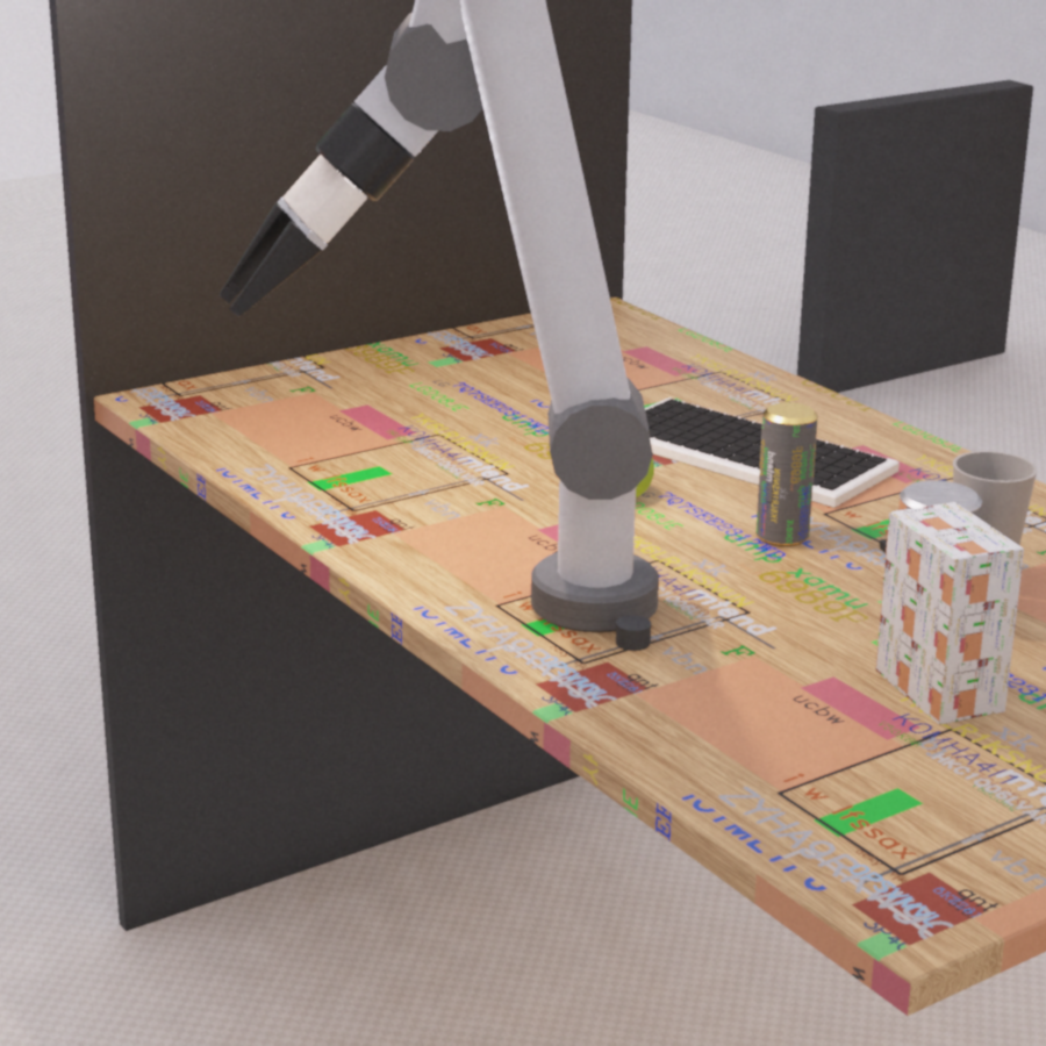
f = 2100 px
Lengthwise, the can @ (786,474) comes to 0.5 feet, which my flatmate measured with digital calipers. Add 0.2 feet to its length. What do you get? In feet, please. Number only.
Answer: 0.7
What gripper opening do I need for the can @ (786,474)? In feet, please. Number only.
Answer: 0.2
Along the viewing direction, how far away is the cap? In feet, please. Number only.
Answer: 6.5
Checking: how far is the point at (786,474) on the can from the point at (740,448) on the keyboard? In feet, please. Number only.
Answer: 0.8
